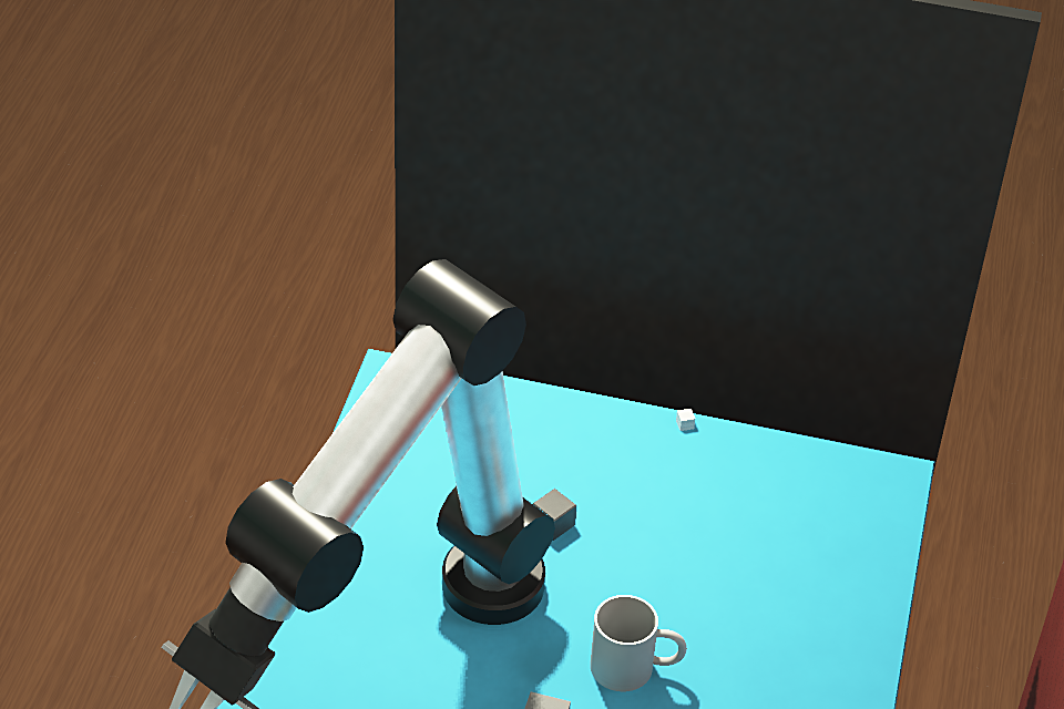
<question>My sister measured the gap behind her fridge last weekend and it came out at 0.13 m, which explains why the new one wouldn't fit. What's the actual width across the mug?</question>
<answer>approx. 0.1 m</answer>
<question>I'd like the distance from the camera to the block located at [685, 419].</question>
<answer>approx. 3 m</answer>
